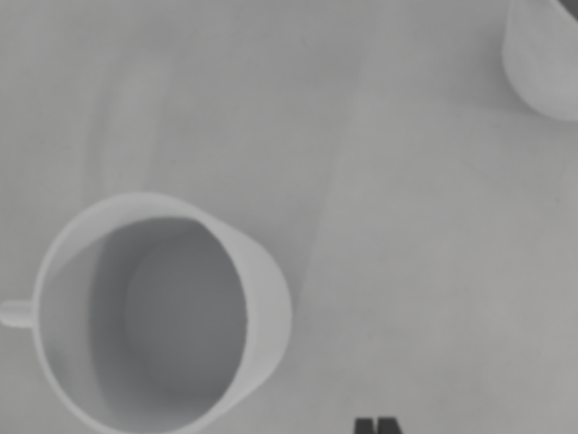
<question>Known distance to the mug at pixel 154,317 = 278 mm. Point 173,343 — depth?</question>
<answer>274 mm</answer>
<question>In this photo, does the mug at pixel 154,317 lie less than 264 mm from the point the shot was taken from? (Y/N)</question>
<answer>N</answer>
